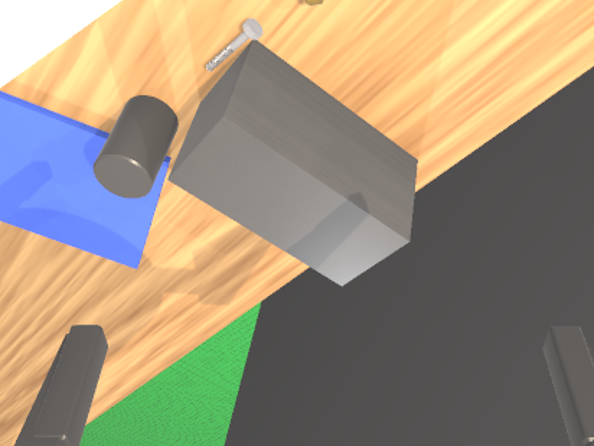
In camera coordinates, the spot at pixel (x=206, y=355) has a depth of 185.7 centimeters.
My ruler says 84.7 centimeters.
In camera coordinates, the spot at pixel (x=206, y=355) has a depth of 84.7 centimeters.
